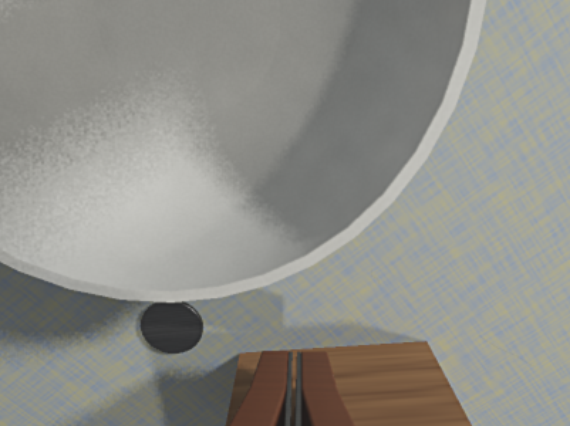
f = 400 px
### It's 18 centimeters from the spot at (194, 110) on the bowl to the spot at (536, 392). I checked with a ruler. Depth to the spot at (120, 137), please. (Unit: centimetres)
13 centimeters.

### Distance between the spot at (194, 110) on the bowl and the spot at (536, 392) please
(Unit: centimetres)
18 centimeters.

